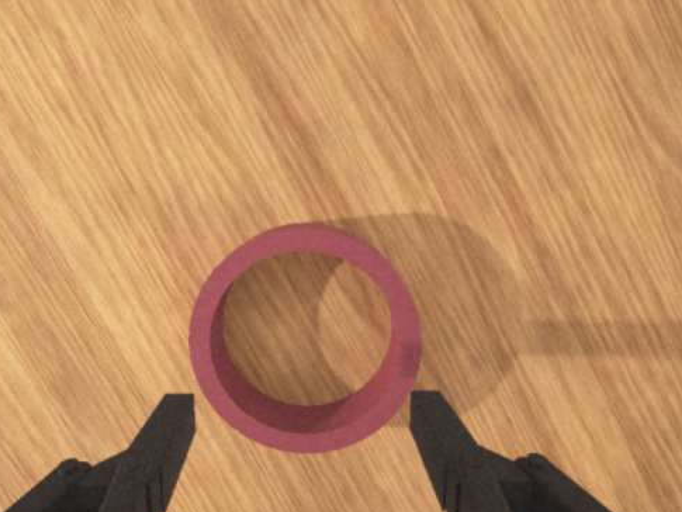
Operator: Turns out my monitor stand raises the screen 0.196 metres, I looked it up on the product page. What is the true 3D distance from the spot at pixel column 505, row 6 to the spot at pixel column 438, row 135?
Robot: About 0.057 metres.
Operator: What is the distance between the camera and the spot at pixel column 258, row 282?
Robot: About 0.209 metres.
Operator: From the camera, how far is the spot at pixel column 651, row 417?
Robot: About 0.224 metres.
